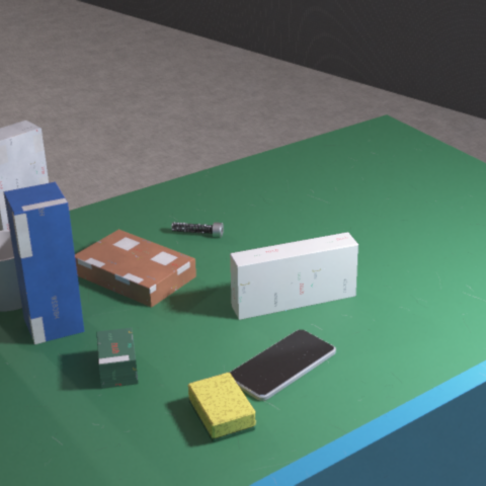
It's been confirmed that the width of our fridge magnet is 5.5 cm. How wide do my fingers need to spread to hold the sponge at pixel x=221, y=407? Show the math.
Distance from the camera ≈ 120.3 cm
Edge pixels: (200, 419), (243, 394)
Size in pixels = √((243 − 200)² + (419 − 394)²) = 50 px
Focal length ≈ 970 px
True size = distance from the camera × size in pixels / focal length = 120.3 × 50 / 970 = 6.2 cm
